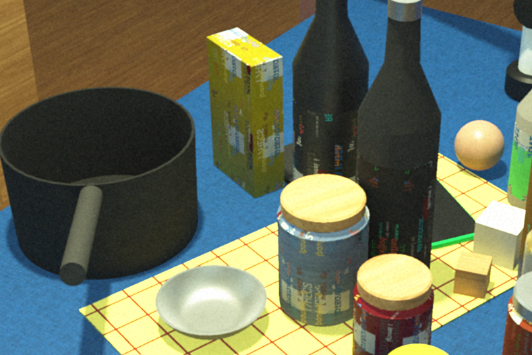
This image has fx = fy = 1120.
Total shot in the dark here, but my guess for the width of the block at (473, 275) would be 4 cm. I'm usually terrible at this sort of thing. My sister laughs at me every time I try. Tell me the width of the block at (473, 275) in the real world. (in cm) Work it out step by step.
Depth: about 108.3 cm
Opposite edges: (455, 271), (489, 278)
Size in pixels = sqrt((489 - 455)^2 + (278 - 271)^2) = 35 px
True size = depth * size in pixels / focal length = 108.3 * 35 / 1120 = 3.4 cm
